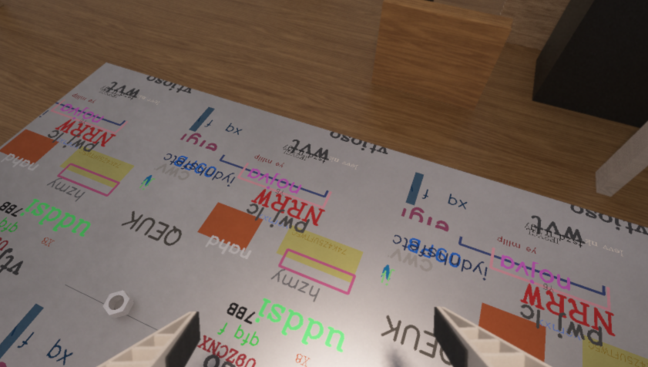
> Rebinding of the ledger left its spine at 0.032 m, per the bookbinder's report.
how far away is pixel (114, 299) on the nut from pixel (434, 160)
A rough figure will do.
1.25 m
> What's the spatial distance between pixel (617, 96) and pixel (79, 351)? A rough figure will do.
1.82 m
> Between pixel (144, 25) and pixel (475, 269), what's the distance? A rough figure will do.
2.12 m
